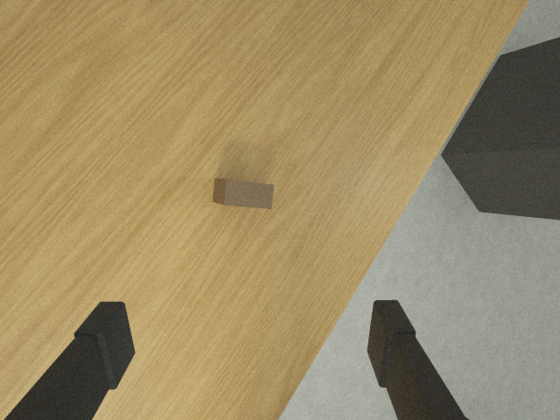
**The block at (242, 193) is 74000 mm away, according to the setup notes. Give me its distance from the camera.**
Roughly 319 mm. The 74000 mm figure must have the wrong number or unit.

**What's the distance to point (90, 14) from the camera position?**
approx. 278 mm

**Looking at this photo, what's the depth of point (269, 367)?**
approx. 405 mm

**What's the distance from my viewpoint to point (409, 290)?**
approx. 1551 mm

